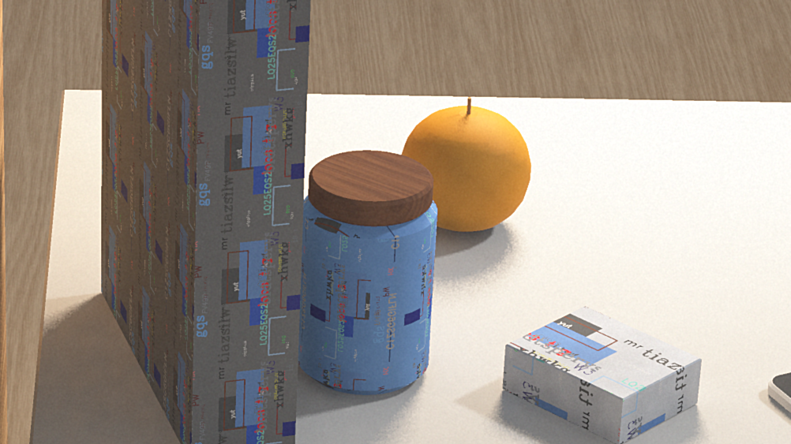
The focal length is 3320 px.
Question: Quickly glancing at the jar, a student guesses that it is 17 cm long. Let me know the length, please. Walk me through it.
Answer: Distance from the camera ≈ 180.5 cm
Endpoints: (363, 394), (372, 150)
Apparent size = √((372 − 363)² + (394 − 150)²) = 244 px
True size = distance from the camera × apparent size ÷ focal length = 180.5 × 244 ÷ 3320 = 13.3 cm
